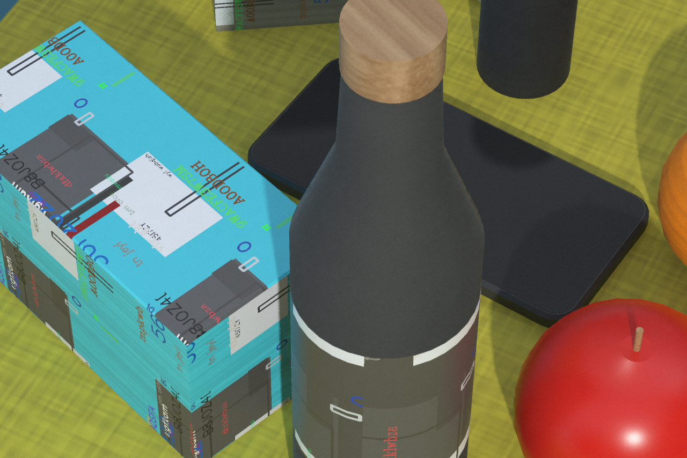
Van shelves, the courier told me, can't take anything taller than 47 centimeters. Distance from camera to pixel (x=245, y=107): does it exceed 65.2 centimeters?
yes
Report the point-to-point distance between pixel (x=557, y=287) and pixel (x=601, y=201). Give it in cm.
4.6 centimeters
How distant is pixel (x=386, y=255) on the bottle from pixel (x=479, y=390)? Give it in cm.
17.3 centimeters
